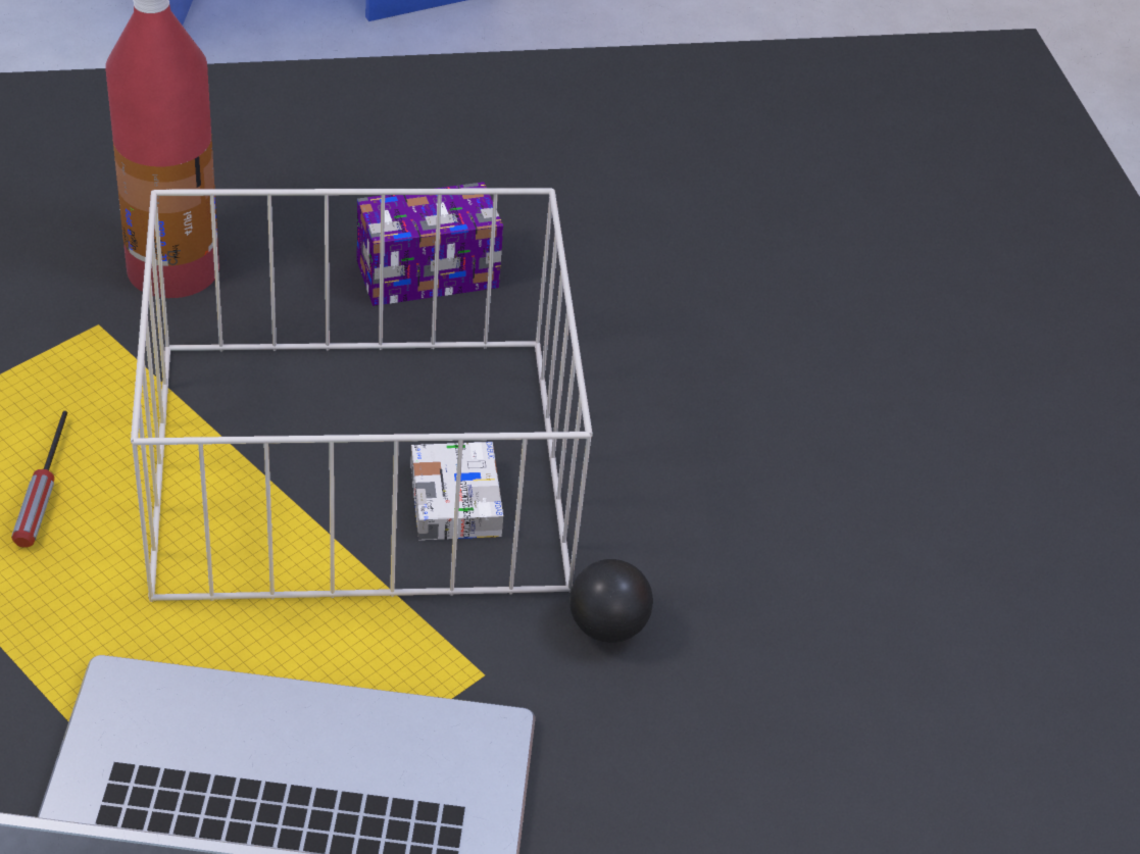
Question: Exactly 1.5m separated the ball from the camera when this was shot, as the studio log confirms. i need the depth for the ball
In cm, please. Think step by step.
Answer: Distance from the camera = 150.0 cm (from the question)
There's nothing to calculate: the depth is 150.0 cm.
